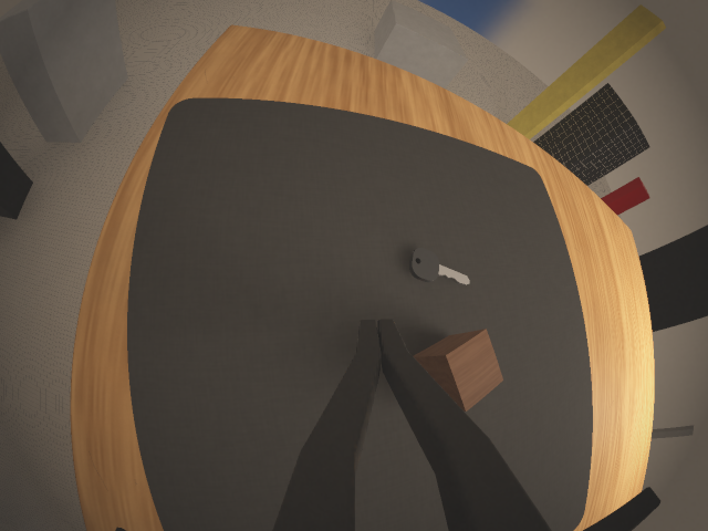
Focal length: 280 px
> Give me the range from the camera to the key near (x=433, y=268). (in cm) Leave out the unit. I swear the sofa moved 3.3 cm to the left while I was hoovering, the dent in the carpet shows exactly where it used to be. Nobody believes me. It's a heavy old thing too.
17.8
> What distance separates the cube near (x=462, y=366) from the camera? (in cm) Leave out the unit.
12.9
